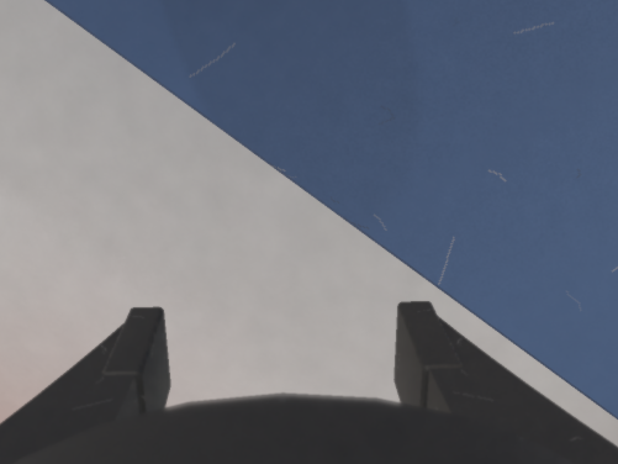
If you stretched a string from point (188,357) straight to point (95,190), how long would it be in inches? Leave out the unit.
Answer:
17.4
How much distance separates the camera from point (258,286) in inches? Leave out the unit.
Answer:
53.8
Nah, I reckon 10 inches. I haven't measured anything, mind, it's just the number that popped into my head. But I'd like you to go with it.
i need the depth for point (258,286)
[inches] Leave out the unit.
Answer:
53.8
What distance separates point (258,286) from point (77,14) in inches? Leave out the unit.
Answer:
46.2
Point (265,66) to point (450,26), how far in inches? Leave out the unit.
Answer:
2.2
